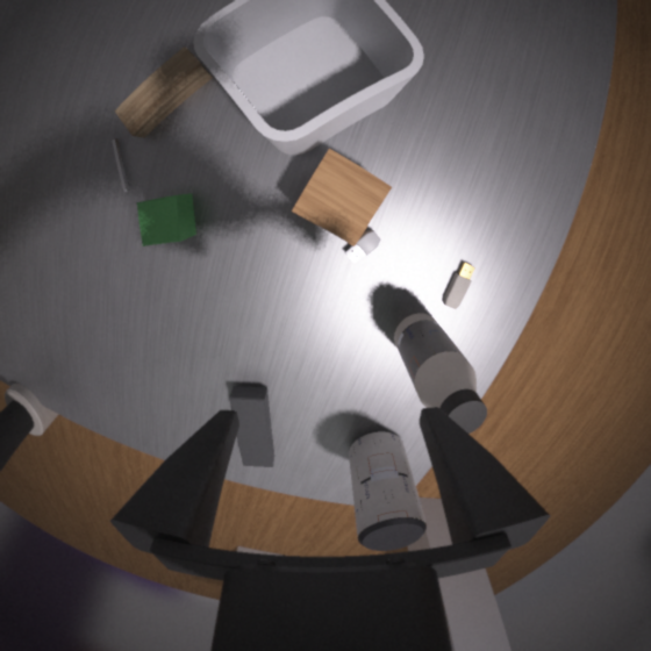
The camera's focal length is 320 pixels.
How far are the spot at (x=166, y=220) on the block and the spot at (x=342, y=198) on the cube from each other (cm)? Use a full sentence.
As the crow flies, the spot at (x=166, y=220) on the block to the spot at (x=342, y=198) on the cube is 12.9 cm.
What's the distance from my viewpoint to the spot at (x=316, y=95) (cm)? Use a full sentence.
The z-distance from the camera to the spot at (x=316, y=95) is 19.8 cm.
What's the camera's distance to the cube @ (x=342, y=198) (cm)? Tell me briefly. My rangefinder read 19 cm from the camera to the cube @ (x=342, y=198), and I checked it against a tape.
The cube @ (x=342, y=198) is at a depth of 19 cm.
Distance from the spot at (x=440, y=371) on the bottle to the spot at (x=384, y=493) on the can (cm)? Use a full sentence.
The spot at (x=384, y=493) on the can and the spot at (x=440, y=371) on the bottle are 13.6 cm apart.
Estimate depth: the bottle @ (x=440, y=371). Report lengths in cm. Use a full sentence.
The distance from the camera to the bottle @ (x=440, y=371) is 20 cm.
